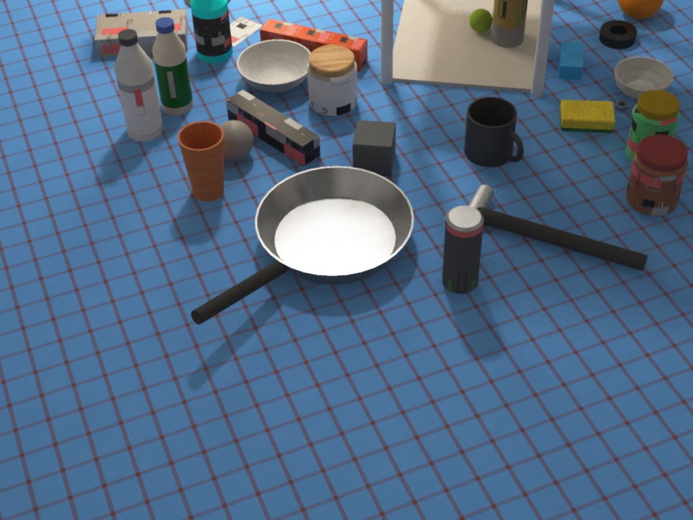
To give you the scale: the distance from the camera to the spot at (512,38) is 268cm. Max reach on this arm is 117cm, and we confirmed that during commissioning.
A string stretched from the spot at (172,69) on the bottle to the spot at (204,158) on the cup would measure 32cm.
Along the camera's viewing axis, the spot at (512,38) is 268cm out.
